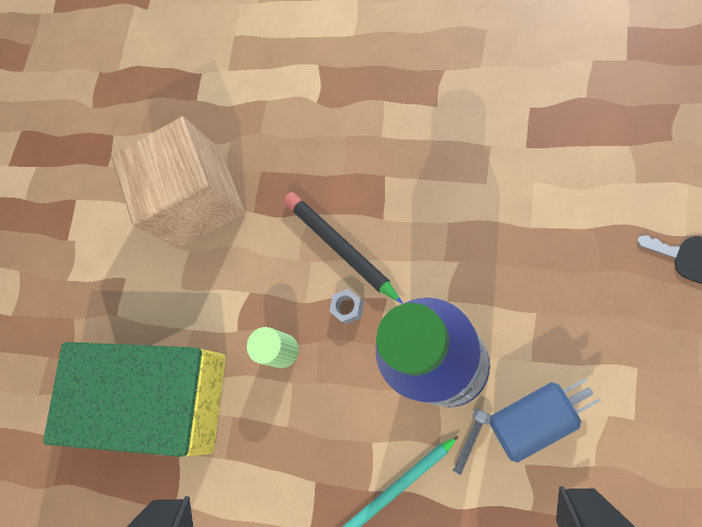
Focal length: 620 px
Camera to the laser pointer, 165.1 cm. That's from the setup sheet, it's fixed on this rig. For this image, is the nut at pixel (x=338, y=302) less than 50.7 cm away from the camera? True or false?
True

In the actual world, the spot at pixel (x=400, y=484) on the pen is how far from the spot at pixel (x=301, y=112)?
My estimate is 26.9 cm.

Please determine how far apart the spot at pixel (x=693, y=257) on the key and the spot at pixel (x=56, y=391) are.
Just about 40.8 cm.

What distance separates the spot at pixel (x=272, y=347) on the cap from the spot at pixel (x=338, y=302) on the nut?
Around 5.3 cm.

